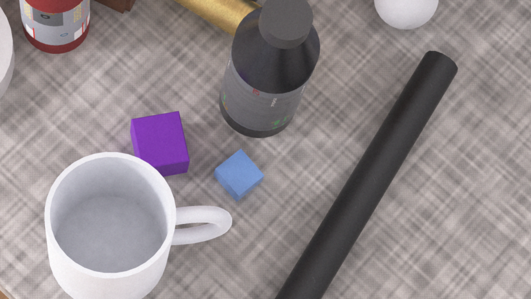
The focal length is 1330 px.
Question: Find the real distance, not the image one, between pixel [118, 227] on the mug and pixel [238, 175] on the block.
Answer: 84 mm

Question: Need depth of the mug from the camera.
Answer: 848 mm

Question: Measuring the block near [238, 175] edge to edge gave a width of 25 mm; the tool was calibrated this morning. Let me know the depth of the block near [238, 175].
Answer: 867 mm

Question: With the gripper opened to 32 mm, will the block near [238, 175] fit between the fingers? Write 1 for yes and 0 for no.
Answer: 1

